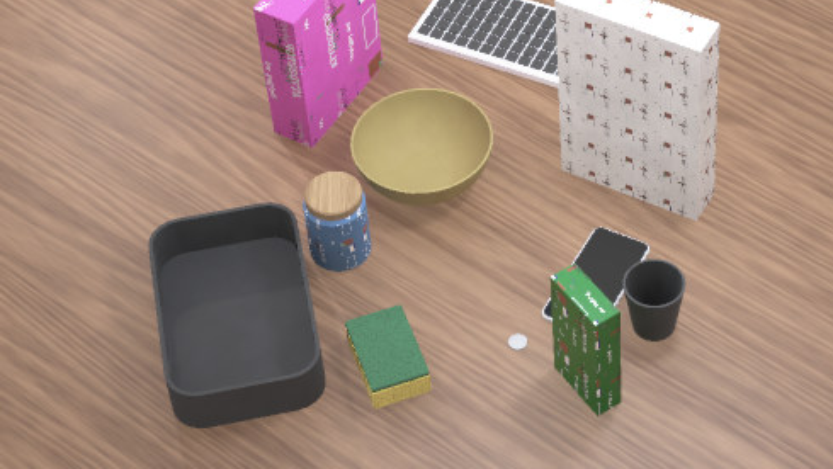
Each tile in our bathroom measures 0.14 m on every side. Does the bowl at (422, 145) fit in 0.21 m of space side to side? Yes
